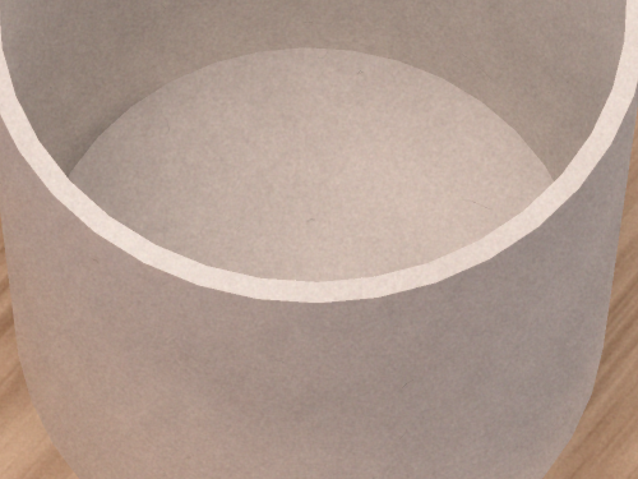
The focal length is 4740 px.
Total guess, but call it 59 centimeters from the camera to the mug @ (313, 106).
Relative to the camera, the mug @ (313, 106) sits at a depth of 73.7 centimeters.
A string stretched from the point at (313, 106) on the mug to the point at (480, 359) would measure 9.7 centimeters.
